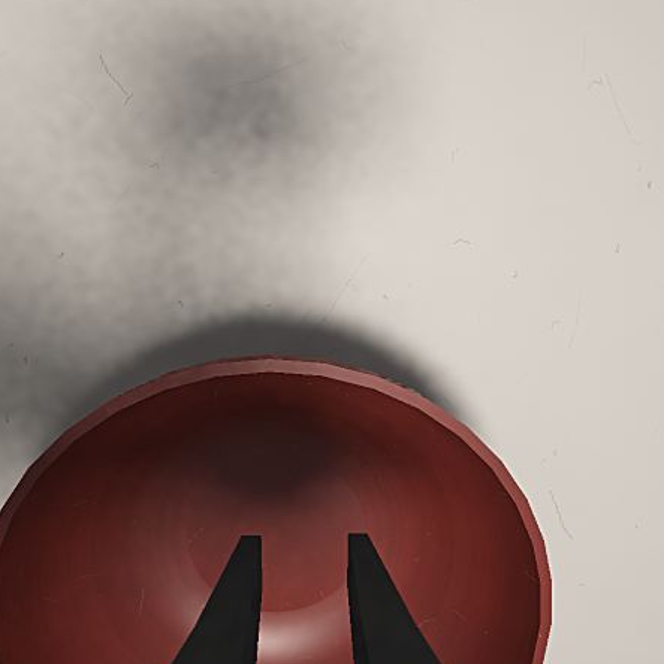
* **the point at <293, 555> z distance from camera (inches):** 8.3
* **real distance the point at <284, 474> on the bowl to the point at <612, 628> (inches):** 5.2
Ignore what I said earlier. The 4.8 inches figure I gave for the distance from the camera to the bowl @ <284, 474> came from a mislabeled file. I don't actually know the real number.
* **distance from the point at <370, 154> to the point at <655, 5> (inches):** 3.5
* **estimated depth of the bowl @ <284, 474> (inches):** 8
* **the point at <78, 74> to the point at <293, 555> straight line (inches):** 6.2
